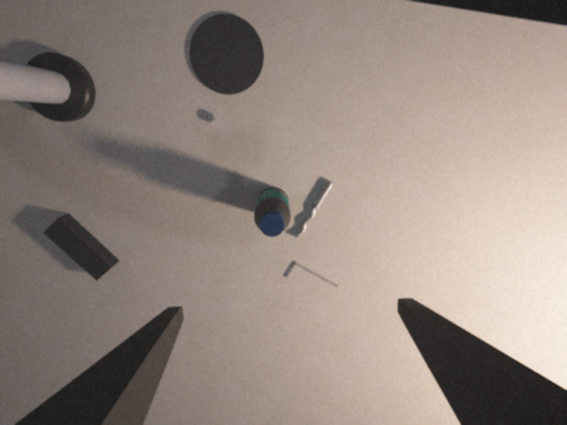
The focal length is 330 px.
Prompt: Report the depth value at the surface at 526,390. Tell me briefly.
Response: The range from the camera to the surface at 526,390 is 2.8 inches.

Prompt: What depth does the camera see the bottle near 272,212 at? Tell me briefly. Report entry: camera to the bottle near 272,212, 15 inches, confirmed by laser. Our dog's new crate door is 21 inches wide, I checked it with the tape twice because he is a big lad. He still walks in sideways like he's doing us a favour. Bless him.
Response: The range from the camera to the bottle near 272,212 is 15 inches.

